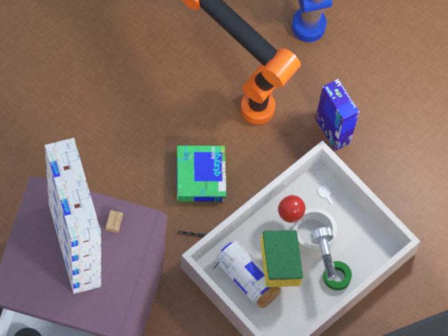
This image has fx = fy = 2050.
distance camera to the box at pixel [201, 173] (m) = 4.4
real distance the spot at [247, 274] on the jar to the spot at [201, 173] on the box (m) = 0.26
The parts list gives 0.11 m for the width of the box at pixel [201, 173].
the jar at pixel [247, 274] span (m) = 0.16
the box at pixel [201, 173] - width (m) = 0.11
